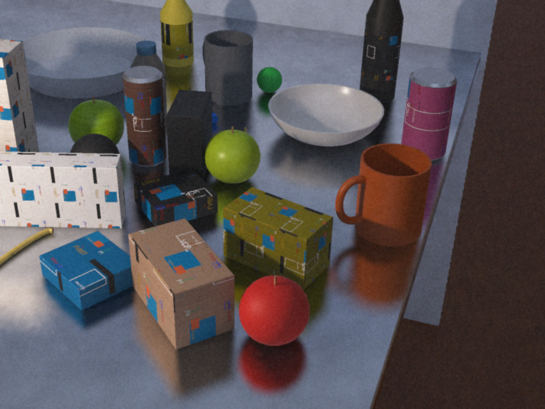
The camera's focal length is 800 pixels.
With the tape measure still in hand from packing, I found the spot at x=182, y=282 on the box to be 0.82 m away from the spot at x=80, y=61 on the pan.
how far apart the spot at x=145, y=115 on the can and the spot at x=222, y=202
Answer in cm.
about 17 centimetres
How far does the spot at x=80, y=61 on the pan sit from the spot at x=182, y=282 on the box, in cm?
82 centimetres
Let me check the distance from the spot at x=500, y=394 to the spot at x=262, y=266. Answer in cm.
about 105.2 centimetres
